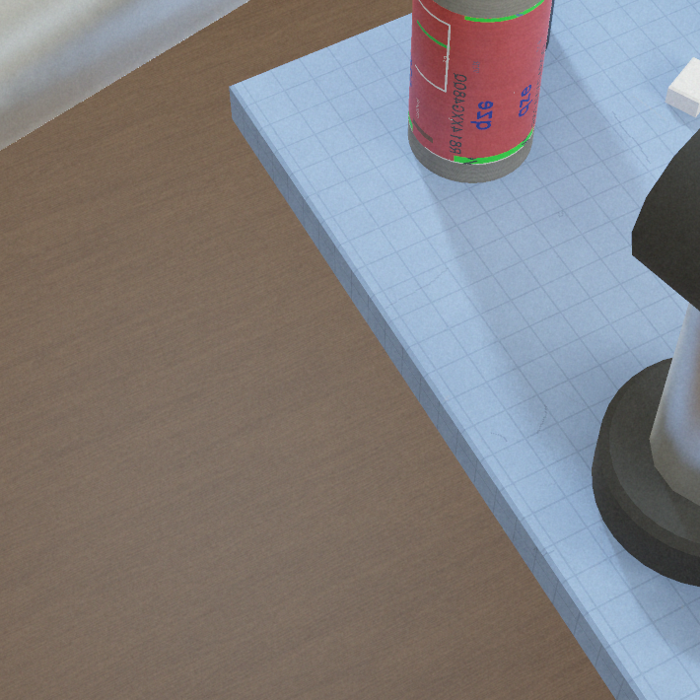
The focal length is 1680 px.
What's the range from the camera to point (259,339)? 189.5 centimetres
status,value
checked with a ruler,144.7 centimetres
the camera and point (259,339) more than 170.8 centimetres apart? no
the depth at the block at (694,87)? 66.4 centimetres
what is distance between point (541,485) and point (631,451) 3.8 centimetres
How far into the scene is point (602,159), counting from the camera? 65.7 centimetres
